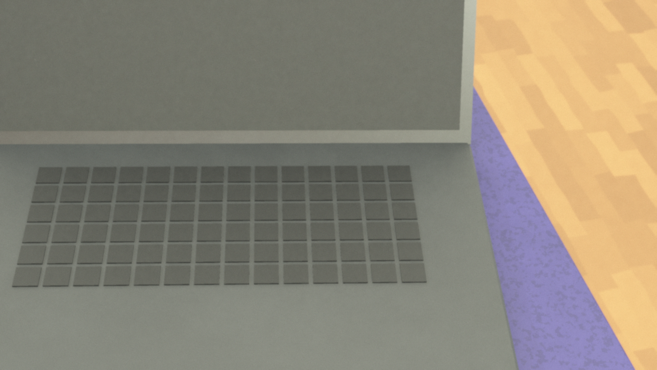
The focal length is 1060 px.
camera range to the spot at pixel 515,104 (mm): 2256
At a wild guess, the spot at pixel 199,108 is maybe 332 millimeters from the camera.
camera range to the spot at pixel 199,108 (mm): 766
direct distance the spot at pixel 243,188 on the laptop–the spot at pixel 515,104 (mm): 1595
